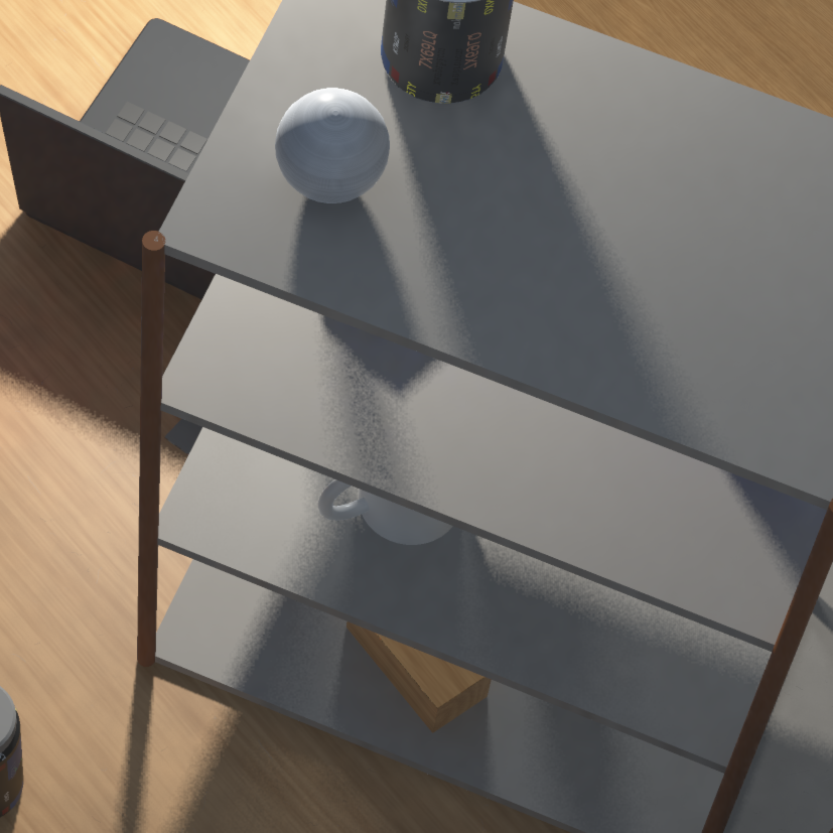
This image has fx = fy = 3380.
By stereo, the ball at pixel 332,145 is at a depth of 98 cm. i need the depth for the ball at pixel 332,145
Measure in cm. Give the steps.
Depth ≈ 98.0 cm (as stated)
There's nothing to calculate: the depth is 98.0 cm.
